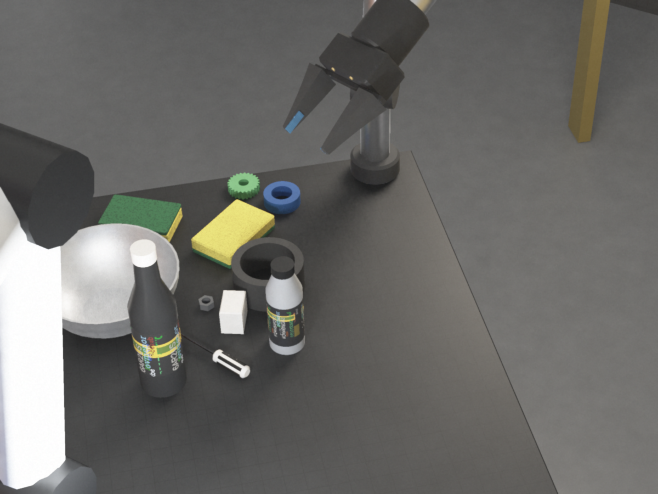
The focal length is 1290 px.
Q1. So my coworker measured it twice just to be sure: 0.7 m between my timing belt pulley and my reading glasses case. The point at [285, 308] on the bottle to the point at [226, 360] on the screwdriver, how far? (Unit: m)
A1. approx. 0.11 m

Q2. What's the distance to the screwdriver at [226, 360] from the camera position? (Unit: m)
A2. approx. 1.68 m

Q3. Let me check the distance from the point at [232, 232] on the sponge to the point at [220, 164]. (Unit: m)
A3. approx. 1.69 m

